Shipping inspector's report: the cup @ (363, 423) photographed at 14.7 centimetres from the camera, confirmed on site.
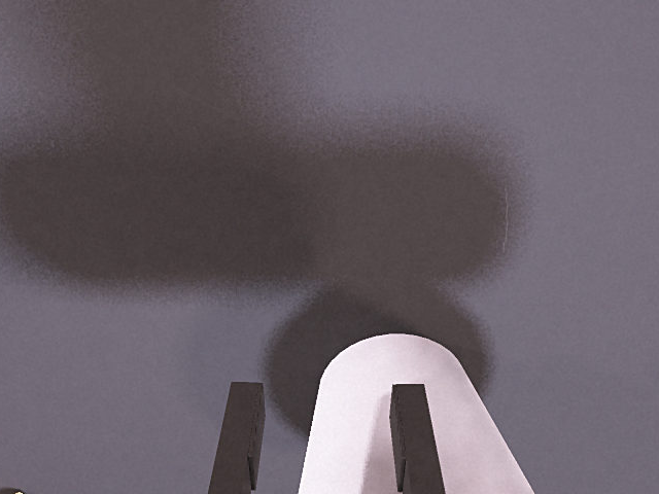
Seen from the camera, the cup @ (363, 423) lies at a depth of 14.7 centimetres.
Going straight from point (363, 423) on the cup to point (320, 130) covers 7.9 centimetres.
